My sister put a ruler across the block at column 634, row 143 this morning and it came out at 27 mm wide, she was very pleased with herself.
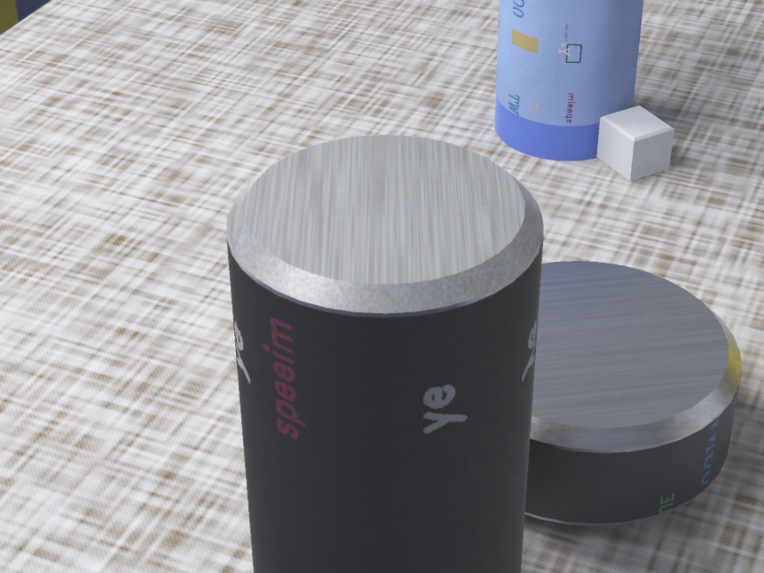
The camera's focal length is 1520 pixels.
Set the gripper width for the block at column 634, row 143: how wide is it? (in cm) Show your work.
Physical span ≈ 2.7 cm (given)
Answer: 2.7 cm
